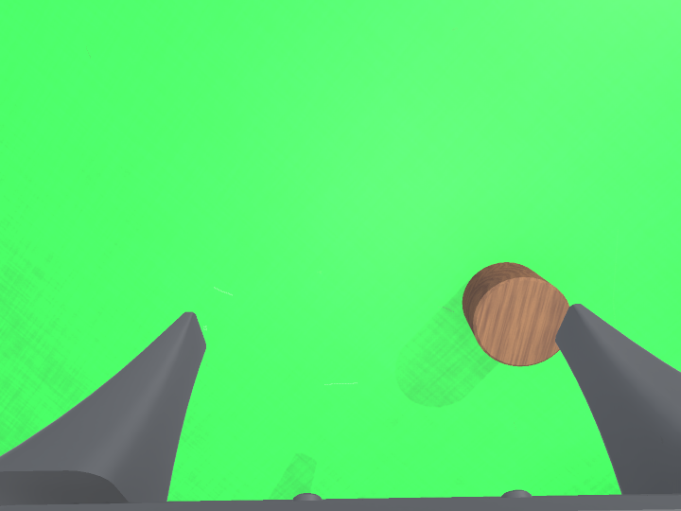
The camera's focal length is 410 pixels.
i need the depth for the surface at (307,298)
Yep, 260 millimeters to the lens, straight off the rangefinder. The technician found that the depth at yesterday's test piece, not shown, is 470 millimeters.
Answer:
Measured from the camera, the surface at (307,298) is 260 millimeters away.
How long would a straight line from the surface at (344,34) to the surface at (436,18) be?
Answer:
Straight-line distance, the surface at (344,34) to the surface at (436,18): 49 millimeters.
